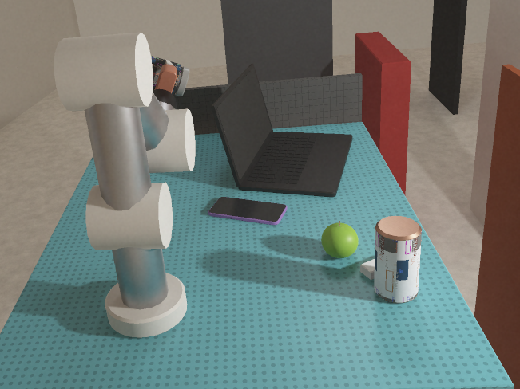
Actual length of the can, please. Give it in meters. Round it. The longest visible dimension of the can is 0.13m.
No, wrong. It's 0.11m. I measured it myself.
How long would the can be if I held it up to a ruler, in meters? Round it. The span of the can along its longest direction is 0.11m.
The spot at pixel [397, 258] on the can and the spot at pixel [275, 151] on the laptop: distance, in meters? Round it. The vector from the spot at pixel [397, 258] on the can to the spot at pixel [275, 151] on the laptop has a length of 0.5m.
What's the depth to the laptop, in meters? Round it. The z-distance from the camera to the laptop is 1.18m.
